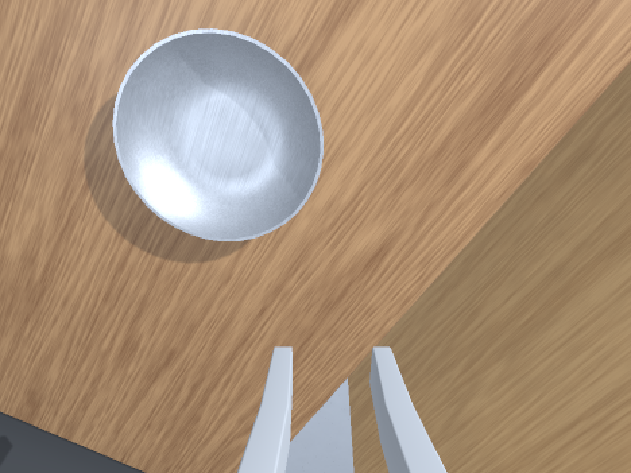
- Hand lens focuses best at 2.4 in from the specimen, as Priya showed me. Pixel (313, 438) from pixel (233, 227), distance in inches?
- 54.6 in
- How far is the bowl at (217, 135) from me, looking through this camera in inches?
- 15.5 in
